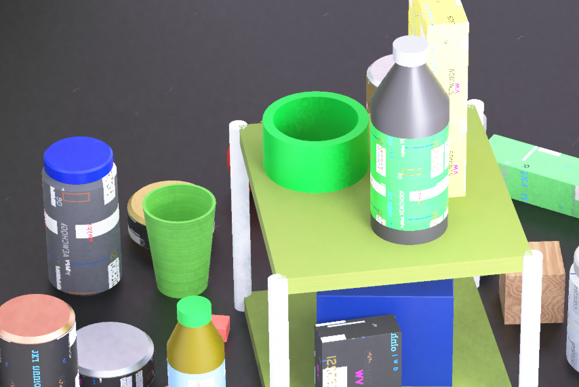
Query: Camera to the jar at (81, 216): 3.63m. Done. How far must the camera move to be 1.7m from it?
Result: 1.93m
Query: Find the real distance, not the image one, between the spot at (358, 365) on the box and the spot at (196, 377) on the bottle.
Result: 0.19m
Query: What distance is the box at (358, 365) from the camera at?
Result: 3.42m
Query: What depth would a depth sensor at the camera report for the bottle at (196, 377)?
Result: 3.39m
